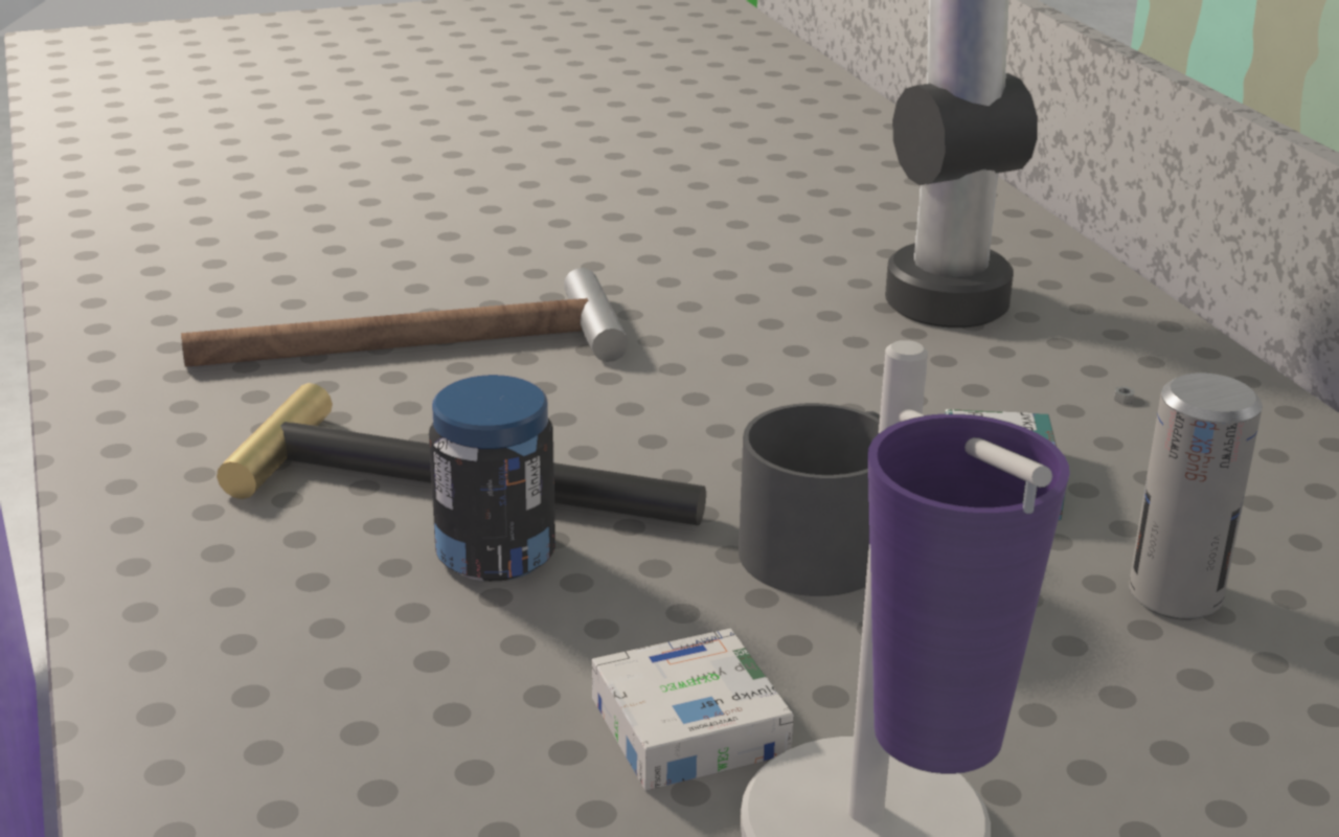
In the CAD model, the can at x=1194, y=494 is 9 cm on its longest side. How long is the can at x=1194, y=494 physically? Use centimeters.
9 cm
